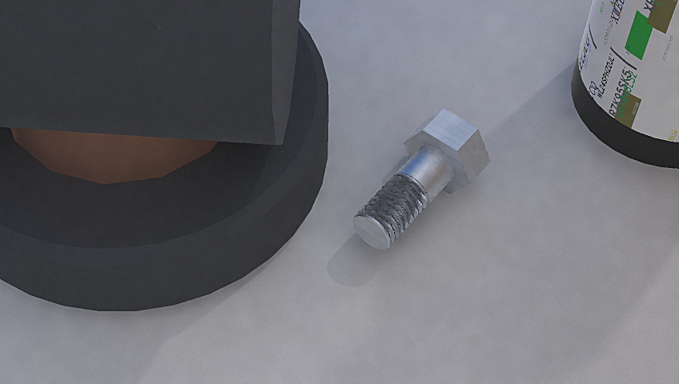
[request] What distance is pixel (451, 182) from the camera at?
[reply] 0.391 metres
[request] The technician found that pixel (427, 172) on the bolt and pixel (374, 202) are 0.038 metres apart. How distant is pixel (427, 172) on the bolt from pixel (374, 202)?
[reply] 0.038 metres
